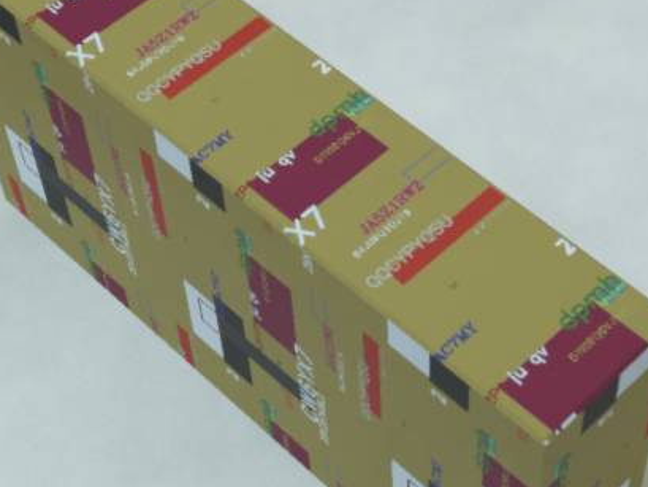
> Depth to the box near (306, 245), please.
30.3 cm
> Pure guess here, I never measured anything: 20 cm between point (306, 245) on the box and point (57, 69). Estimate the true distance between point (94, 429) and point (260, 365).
5.2 cm
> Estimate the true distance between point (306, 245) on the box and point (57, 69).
7.3 cm
